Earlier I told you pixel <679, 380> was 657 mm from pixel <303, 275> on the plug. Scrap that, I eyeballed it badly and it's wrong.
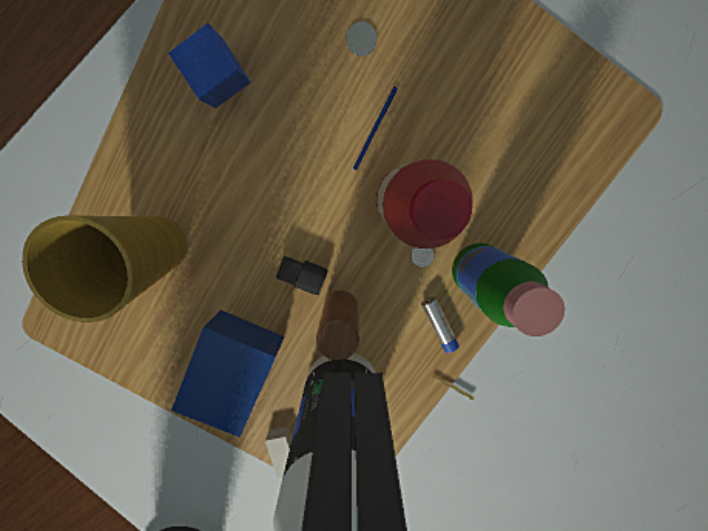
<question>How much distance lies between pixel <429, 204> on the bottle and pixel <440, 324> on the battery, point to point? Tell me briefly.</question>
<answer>Approximately 157 mm.</answer>
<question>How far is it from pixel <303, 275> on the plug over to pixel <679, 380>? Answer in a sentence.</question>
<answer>The distance is about 361 mm.</answer>
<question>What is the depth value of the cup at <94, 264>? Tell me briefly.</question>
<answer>Estimated at 271 mm.</answer>
